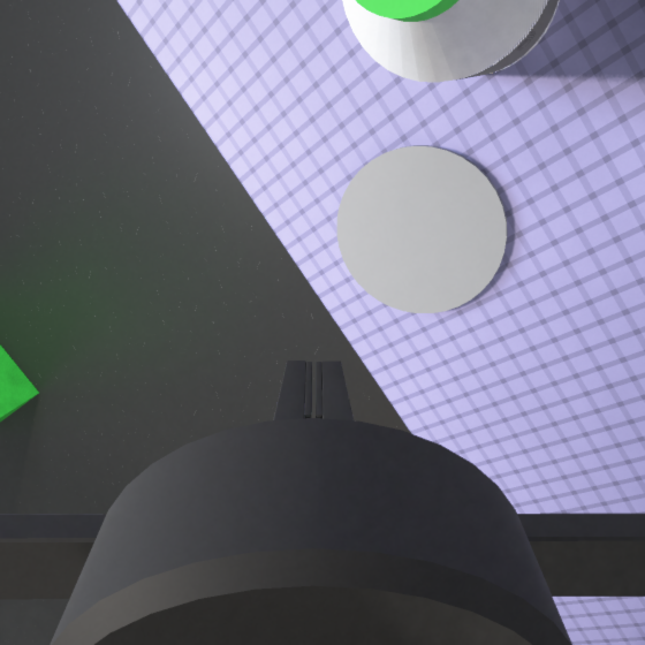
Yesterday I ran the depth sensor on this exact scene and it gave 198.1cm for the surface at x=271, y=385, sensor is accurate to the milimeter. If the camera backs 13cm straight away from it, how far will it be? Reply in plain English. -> That would be 211.1cm.
